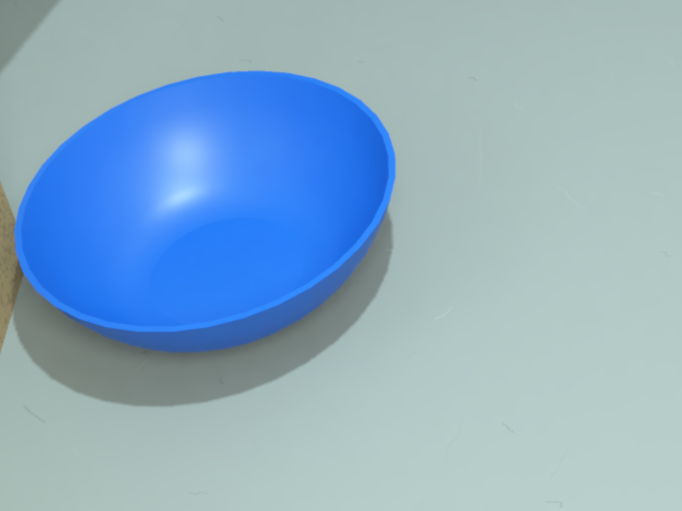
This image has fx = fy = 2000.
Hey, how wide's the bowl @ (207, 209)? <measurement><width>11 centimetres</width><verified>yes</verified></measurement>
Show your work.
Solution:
Actual size ≈ 11.0 cm (your figure)
Answer: 11.0 cm
